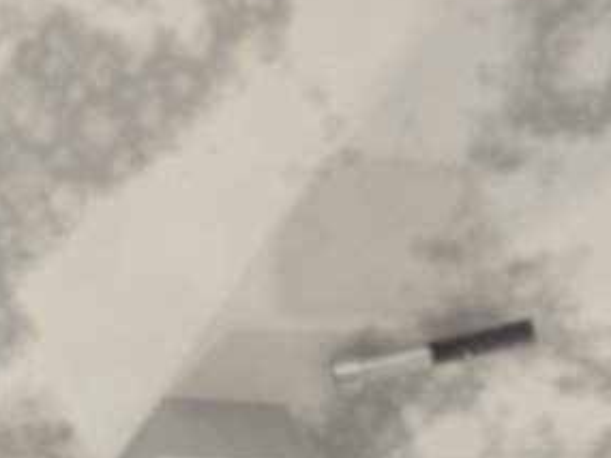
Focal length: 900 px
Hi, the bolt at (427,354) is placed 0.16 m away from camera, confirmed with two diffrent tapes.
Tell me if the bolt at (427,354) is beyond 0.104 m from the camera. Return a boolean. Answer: True
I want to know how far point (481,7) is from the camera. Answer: 0.148 m
